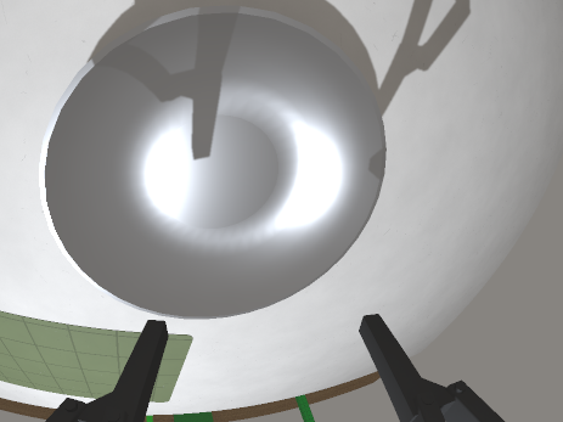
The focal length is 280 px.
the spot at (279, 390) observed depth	47 centimetres
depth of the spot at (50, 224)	10 centimetres
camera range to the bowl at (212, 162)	15 centimetres
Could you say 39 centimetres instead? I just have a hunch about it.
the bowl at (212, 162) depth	15 centimetres
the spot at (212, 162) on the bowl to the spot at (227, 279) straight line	9 centimetres
